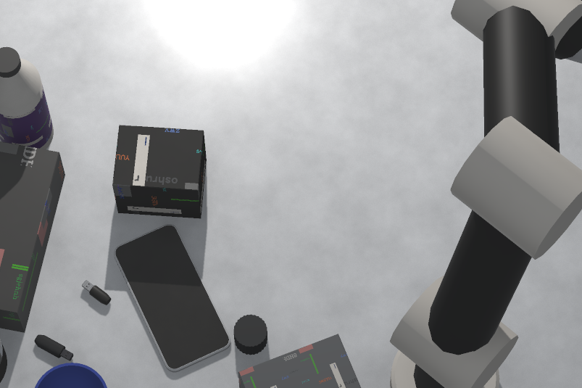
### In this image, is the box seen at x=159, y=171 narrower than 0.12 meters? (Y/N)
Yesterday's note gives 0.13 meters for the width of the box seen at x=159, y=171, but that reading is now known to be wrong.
Y

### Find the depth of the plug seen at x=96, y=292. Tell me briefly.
The depth is 2.31 meters.

